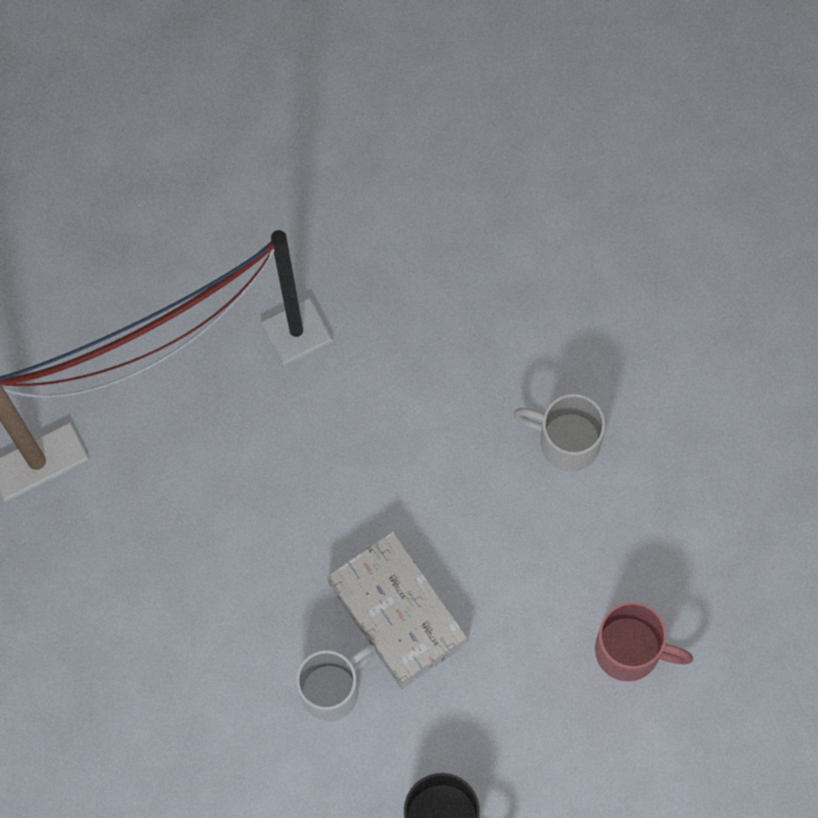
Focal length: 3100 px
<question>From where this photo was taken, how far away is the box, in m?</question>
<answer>3.61 m, roughly.</answer>
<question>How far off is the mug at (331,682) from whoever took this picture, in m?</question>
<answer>That's 3.65 m.</answer>
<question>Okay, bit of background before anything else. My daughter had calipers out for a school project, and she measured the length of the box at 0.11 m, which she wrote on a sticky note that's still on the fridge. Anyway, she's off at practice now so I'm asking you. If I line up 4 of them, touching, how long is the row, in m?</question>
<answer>Going by the figure you gave, it's 0.44 m.</answer>
